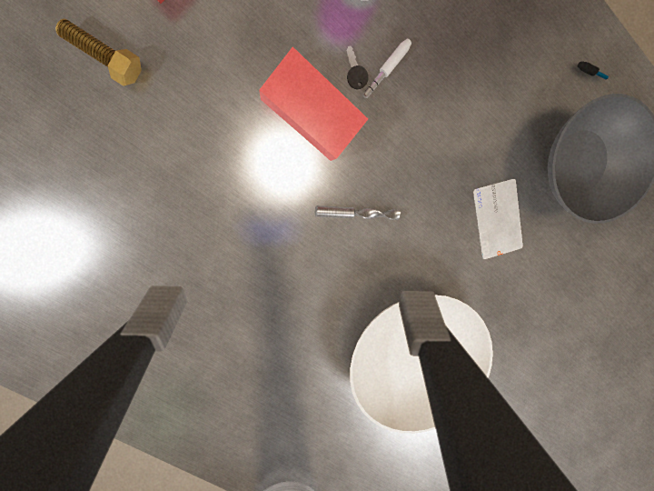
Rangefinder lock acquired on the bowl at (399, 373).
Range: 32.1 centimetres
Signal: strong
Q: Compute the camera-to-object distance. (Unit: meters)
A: 0.321 m from the camera.
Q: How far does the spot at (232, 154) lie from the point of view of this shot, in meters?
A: That's 0.261 m.
